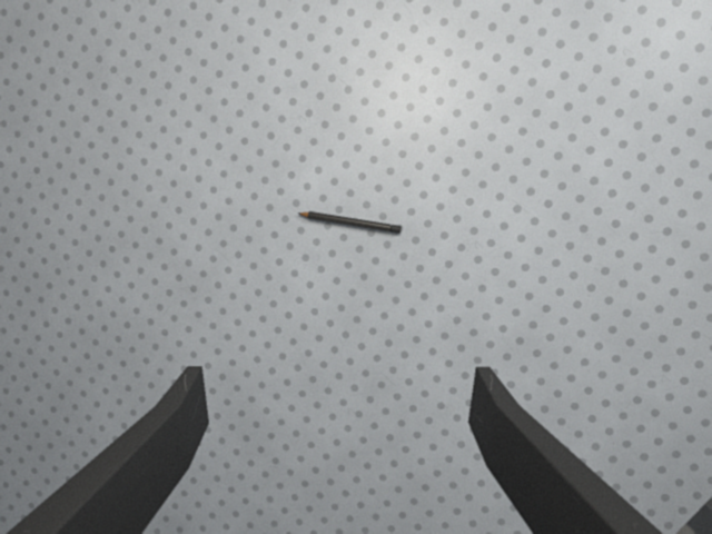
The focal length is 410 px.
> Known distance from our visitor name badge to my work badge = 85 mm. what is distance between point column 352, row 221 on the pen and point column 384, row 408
184 mm.
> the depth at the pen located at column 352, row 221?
382 mm.
